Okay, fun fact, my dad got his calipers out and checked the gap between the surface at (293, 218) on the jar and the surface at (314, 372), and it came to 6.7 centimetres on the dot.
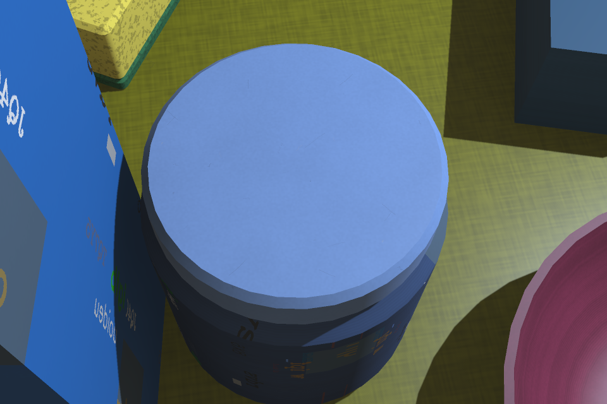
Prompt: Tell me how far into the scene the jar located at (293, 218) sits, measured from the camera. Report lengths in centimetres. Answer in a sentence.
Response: Relative to the camera, the jar located at (293, 218) sits at a depth of 22.4 centimetres.

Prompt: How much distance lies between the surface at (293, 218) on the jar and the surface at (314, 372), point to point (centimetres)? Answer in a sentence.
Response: A string stretched from the surface at (293, 218) on the jar to the surface at (314, 372) would measure 6.7 centimetres.

